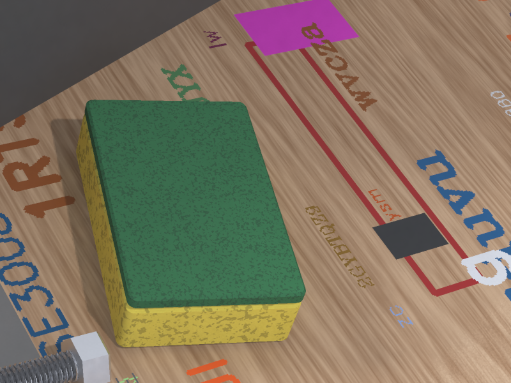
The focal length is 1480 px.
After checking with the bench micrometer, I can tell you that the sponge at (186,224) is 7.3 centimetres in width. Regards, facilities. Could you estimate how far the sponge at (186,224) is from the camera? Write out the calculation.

Real size ≈ 7.3 cm (given)
Edge pixels: (95, 239), (276, 201)
Size in pixels = sqrt((276 - 95)^2 + (239 - 201)^2) = 185 px
Depth = focal length * real size / size in pixels = 1480 * 7.3 / 185 = 58.4 cm
